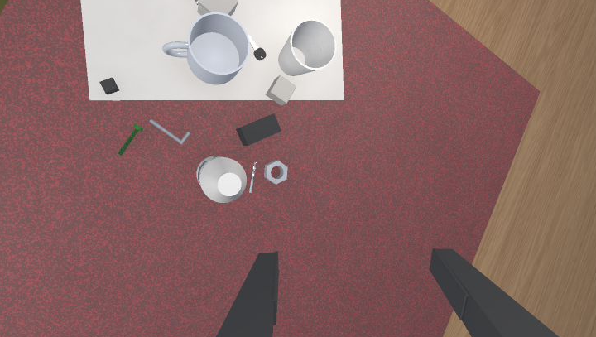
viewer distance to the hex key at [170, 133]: 21.9 inches
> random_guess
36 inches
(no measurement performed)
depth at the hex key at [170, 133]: 21.9 inches
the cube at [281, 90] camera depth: 23 inches
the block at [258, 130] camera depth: 22.1 inches
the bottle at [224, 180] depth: 16.4 inches
